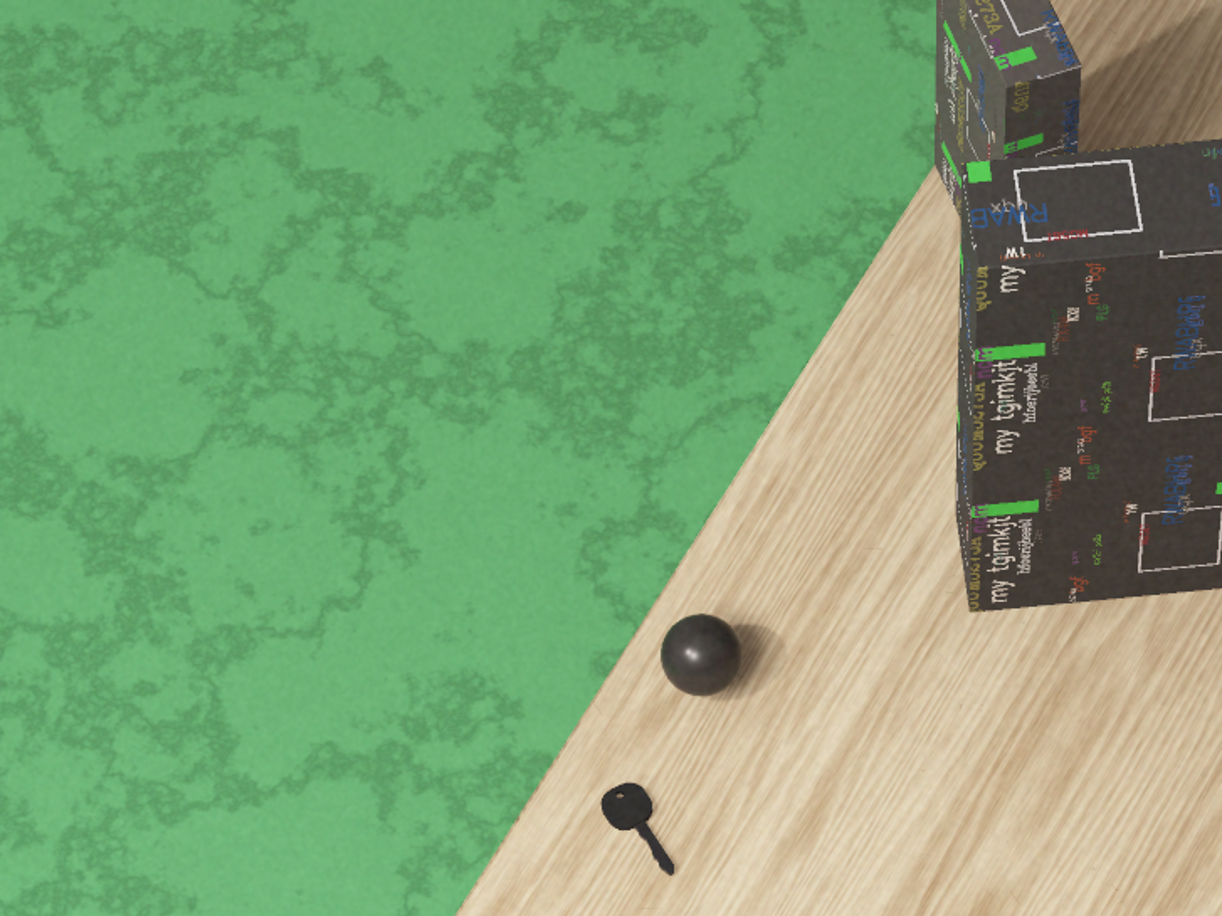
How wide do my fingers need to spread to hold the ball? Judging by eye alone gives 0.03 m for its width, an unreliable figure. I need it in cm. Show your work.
Depth ≈ 282.8 cm
Edge pixels: (661, 655), (742, 655)
Apparent span = 742 − 661 = 81 px
Focal length ≈ 5920 px
Physical span = depth × apparent span ÷ focal length = 282.8 × 81 ÷ 5920 = 3.9 cm
